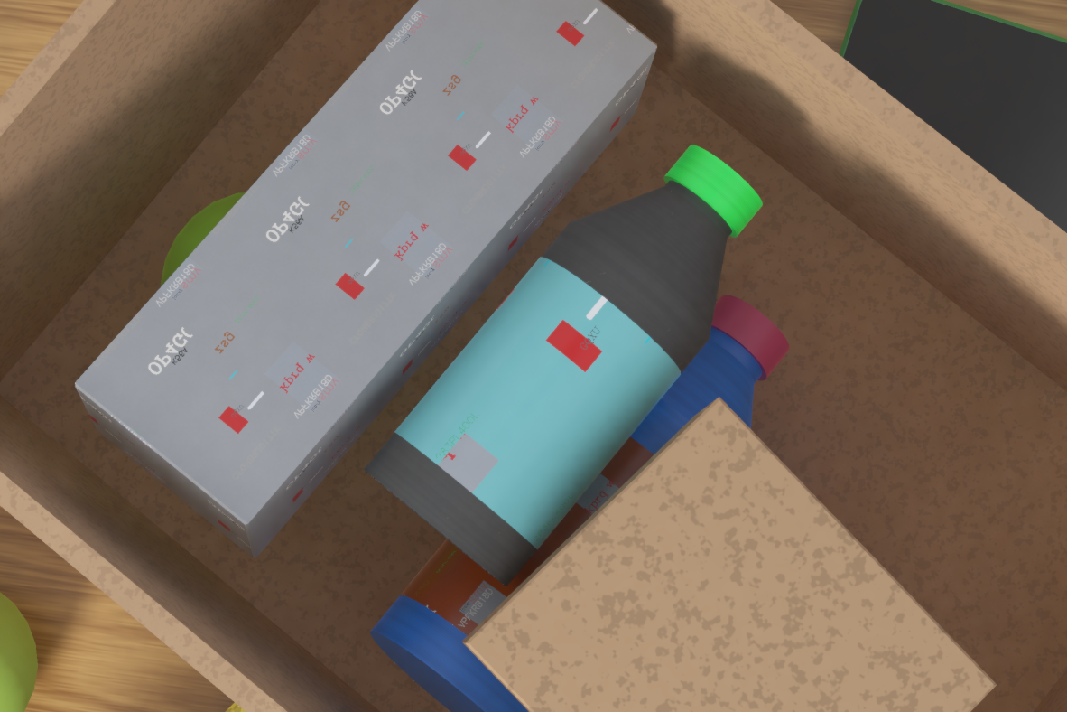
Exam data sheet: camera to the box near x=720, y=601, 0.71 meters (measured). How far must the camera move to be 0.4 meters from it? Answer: 0.31 meters
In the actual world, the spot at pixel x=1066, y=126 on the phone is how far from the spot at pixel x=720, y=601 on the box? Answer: 0.268 meters
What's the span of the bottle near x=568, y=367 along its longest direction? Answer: 0.145 meters
